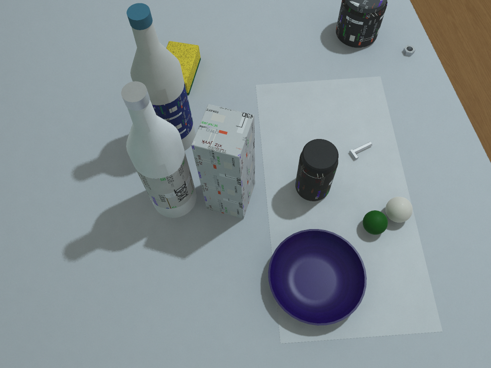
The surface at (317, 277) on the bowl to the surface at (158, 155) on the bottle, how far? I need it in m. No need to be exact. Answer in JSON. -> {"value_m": 0.32}
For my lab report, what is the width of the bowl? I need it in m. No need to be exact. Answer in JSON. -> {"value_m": 0.15}
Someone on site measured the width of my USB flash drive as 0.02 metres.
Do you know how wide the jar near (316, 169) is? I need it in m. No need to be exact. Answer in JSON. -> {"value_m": 0.06}
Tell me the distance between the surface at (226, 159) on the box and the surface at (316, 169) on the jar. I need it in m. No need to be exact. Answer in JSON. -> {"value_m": 0.16}
